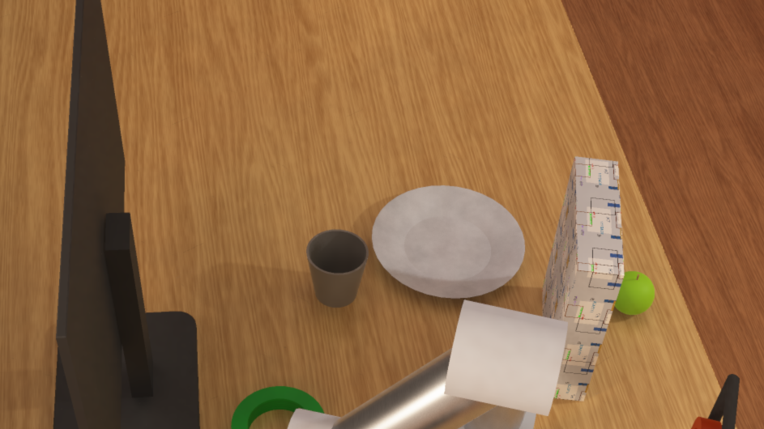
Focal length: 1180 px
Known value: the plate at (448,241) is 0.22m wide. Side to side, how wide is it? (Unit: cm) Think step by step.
Physical size = 22.0 cm, as given
So the width is 22.0 cm.
